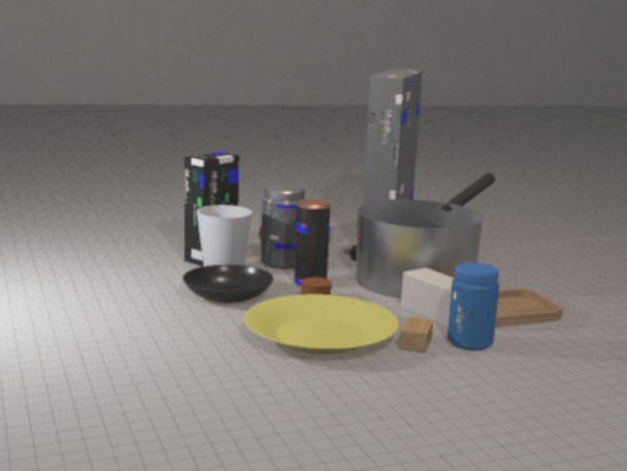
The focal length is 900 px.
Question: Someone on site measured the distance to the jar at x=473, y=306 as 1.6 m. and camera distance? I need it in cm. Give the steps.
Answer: Depth = 160.0 cm (from the question)
There's nothing to calculate: the depth is 160.0 cm.
